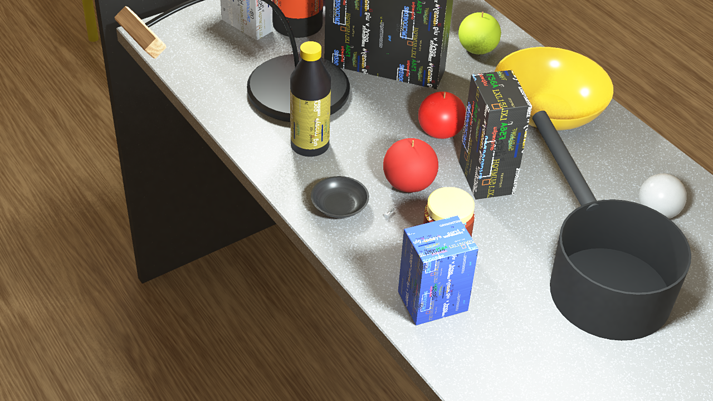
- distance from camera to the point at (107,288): 2.36m
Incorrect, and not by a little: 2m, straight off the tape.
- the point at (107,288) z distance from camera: 2m
